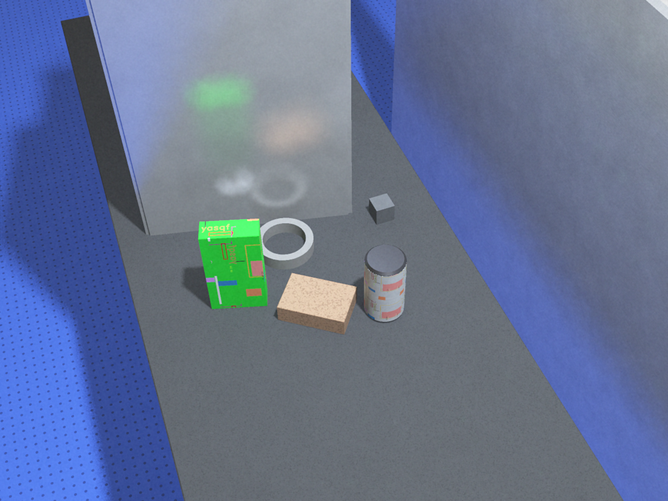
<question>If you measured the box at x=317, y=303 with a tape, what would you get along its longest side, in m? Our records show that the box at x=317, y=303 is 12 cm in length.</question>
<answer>0.12 meters</answer>
